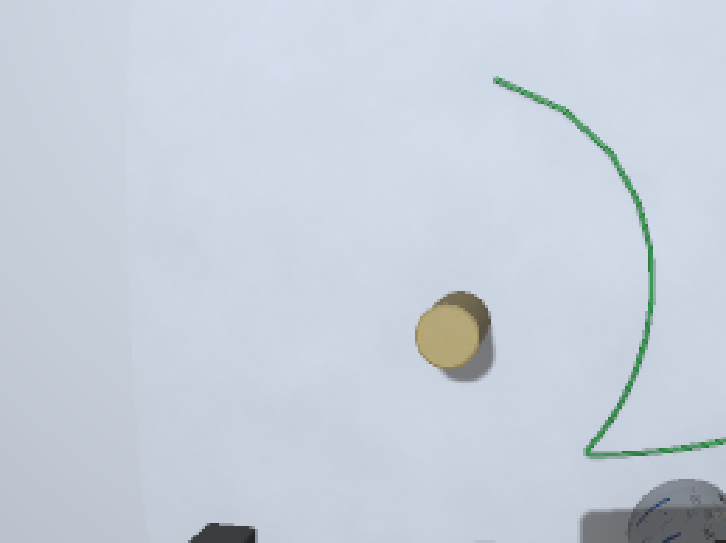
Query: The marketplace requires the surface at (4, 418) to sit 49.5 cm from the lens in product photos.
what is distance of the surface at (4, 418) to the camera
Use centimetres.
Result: About 56.6 cm.
